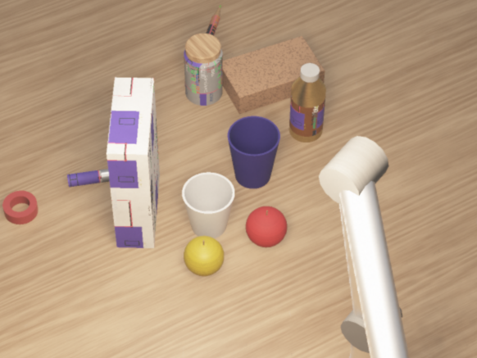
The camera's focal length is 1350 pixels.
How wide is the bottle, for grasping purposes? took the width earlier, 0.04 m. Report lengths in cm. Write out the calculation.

Actual size = 4.0 cm (given)
No estimate is needed, so the answer is 4.0 cm.
